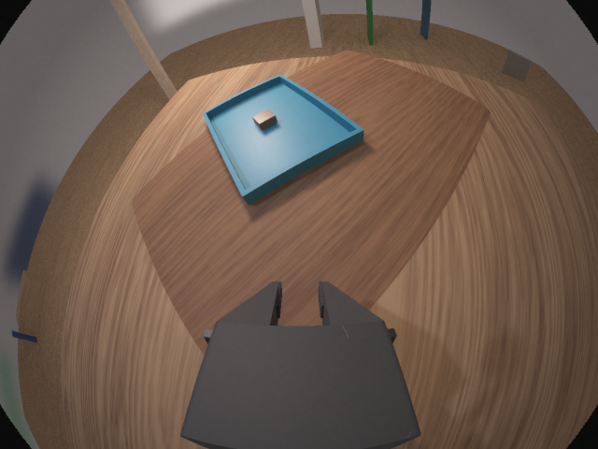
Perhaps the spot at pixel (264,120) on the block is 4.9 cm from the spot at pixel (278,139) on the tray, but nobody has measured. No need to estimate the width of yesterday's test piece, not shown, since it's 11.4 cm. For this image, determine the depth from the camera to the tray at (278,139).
28.5 cm, roughly.
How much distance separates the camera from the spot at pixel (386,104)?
It's roughly 29.2 cm from the lens.
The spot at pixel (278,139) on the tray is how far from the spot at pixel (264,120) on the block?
4.2 cm
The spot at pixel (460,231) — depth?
18.9 cm or so.
